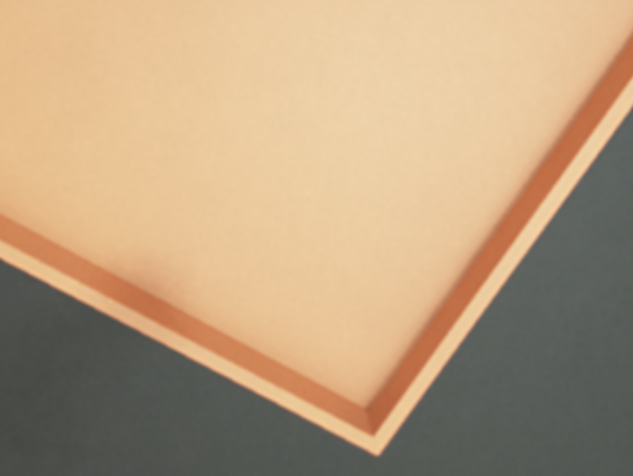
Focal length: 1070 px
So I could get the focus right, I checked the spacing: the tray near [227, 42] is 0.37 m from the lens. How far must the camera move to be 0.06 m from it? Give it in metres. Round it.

0.31 m

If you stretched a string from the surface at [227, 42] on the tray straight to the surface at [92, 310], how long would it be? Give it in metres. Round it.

0.12 m

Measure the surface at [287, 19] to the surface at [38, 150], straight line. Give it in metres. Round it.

0.1 m

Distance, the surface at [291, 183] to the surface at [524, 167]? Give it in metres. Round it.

0.08 m

